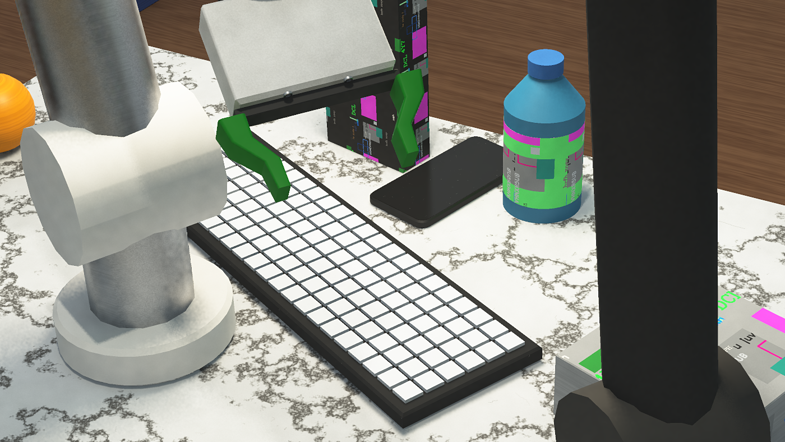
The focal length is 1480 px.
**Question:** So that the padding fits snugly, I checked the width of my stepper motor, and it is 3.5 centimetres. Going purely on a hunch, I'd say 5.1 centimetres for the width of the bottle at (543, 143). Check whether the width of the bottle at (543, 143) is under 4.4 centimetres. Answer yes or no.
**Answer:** no

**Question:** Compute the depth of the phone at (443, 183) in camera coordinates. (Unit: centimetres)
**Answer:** about 132.1 centimetres

